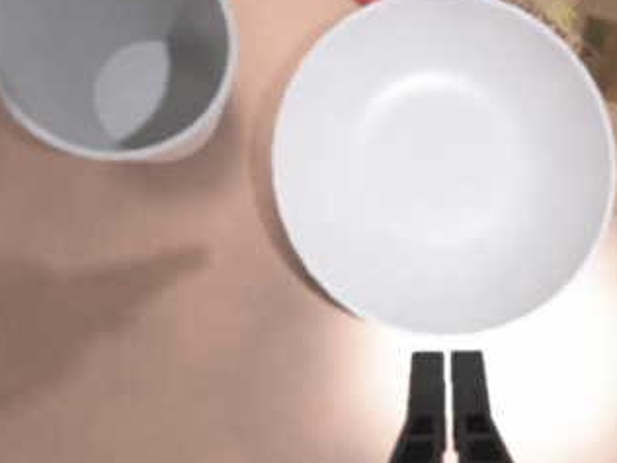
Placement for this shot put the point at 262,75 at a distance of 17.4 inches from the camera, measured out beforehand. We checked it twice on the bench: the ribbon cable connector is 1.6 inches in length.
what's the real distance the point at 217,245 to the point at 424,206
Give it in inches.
5
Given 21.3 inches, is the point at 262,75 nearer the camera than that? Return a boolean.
True
